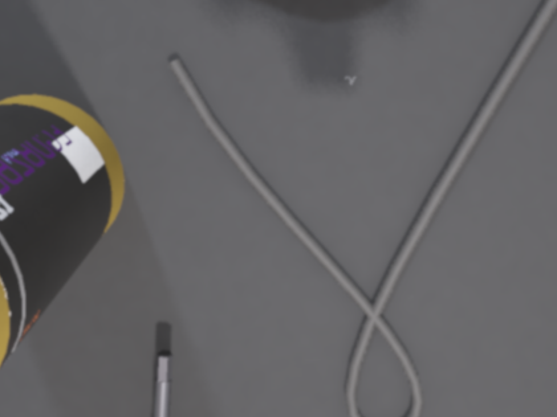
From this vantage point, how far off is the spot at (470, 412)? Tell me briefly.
About 25.4 centimeters from the camera.
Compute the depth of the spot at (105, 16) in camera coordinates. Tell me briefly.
I'd estimate 21.3 centimeters.
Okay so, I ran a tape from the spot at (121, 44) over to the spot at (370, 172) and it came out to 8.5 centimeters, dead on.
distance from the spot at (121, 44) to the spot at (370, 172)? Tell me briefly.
Using the given value, 8.5 centimeters.
